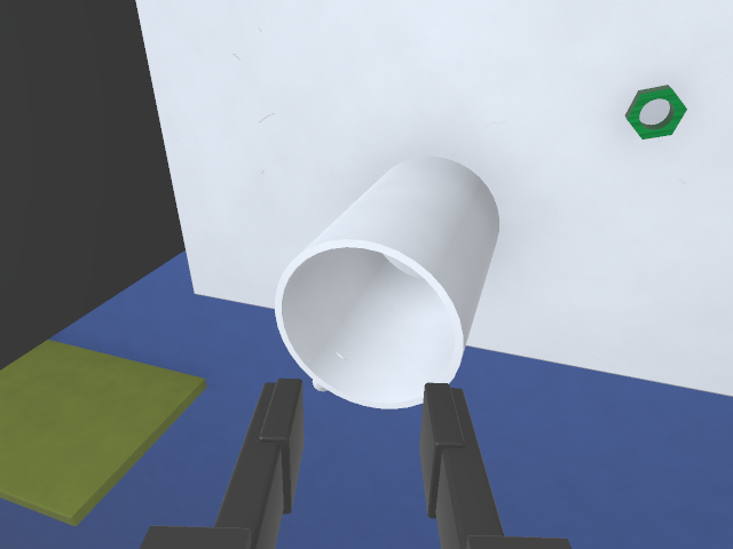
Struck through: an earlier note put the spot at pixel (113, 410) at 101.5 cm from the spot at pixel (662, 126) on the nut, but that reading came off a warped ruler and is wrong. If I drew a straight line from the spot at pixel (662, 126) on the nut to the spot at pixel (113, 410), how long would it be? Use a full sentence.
A straight line from the spot at pixel (662, 126) on the nut to the spot at pixel (113, 410) would be 137.9 cm long.

